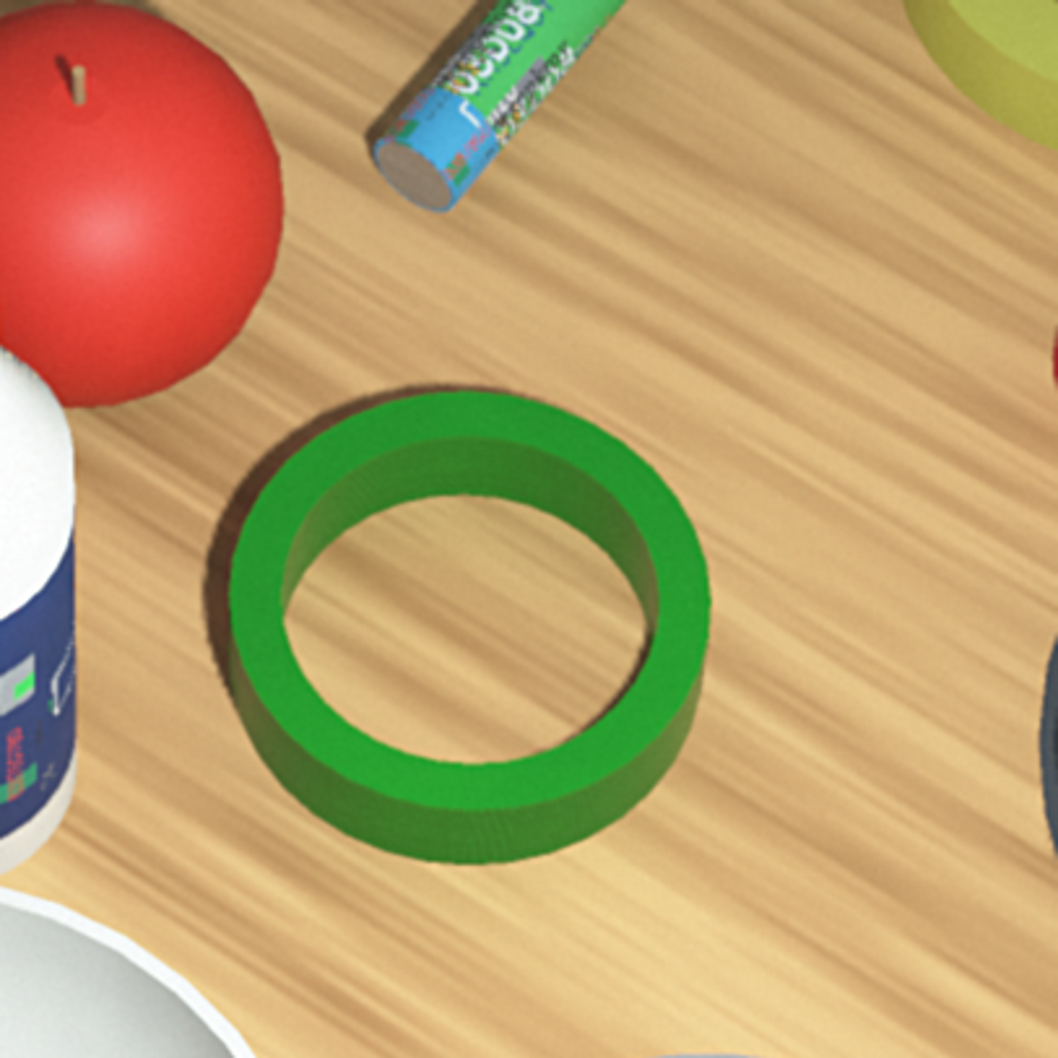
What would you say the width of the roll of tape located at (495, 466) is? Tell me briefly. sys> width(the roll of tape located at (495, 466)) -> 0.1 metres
It's 0.1 metres, as stated.
